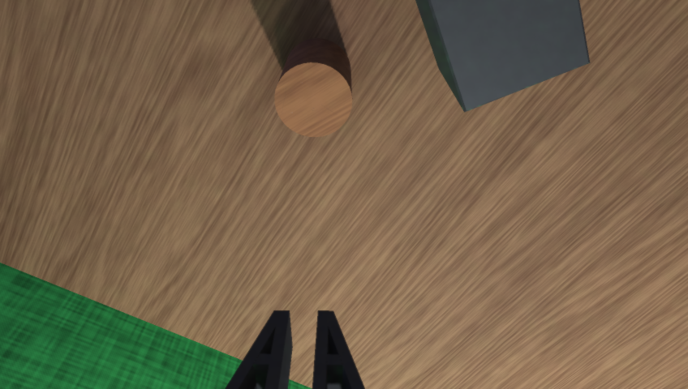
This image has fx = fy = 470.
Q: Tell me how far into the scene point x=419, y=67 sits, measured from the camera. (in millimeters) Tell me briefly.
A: I'd say 222 mm.
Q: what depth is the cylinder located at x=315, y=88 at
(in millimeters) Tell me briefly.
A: I'd estimate 186 mm.
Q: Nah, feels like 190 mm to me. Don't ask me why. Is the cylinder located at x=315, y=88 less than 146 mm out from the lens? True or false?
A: false
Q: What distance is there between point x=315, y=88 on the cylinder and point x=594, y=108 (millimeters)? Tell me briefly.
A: They're about 142 mm apart.
